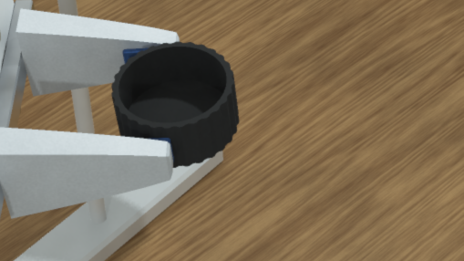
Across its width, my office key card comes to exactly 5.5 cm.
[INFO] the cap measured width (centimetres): 3.6
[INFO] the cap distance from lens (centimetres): 44.2
